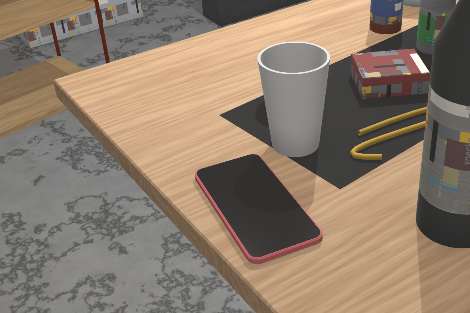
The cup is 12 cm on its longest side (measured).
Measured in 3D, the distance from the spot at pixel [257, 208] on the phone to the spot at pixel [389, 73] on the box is 27 cm.
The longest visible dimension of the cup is 12 cm.
